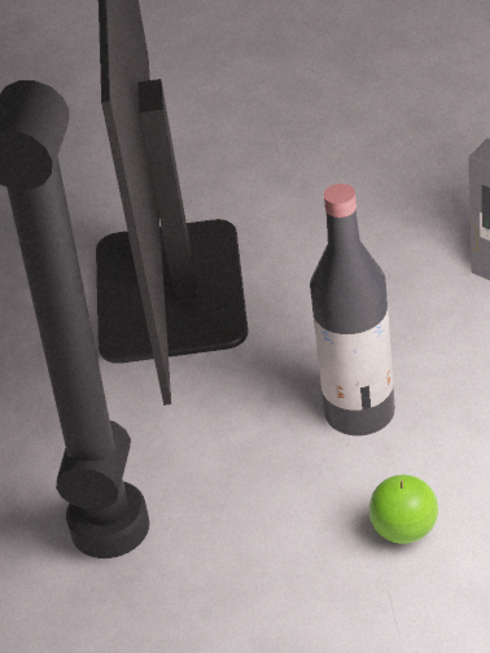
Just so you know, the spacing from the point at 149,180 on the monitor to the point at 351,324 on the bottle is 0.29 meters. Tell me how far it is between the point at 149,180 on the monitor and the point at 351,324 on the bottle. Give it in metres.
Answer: 0.29 meters
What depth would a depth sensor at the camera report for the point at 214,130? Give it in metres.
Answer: approximately 2.26 meters
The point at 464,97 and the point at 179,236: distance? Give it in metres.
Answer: approximately 0.5 meters
